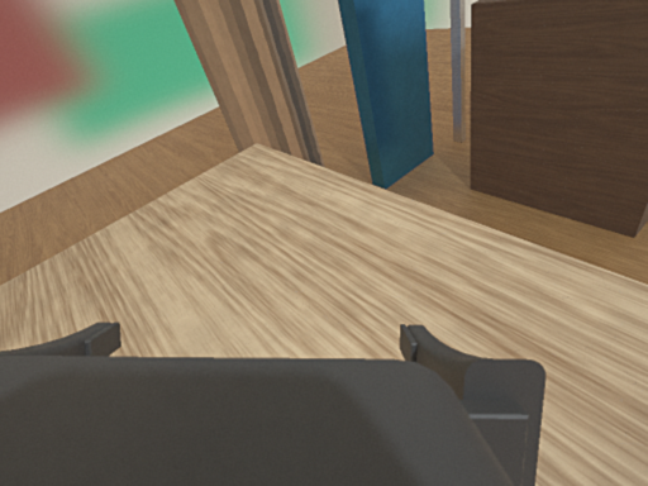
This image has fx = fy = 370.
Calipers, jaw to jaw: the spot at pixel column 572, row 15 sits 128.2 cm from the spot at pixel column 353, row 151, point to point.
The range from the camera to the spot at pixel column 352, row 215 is 41.7 cm.
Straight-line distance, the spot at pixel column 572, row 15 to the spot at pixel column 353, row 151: 128.2 cm.
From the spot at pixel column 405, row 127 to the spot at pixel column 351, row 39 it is 47.2 cm.
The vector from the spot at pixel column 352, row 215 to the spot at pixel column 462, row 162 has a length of 156.5 cm.
